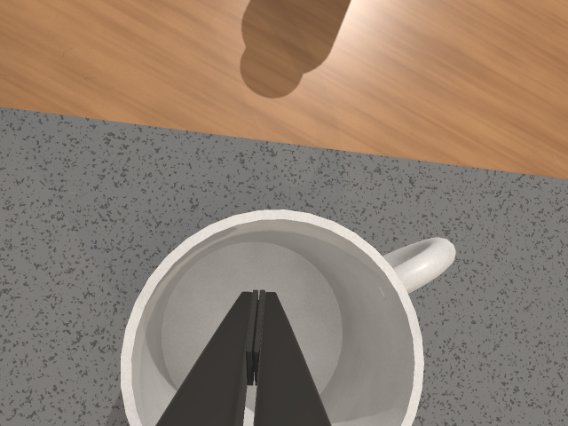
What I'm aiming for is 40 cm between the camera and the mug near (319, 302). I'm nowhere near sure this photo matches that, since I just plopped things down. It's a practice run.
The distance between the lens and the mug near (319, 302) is 23.9 cm.
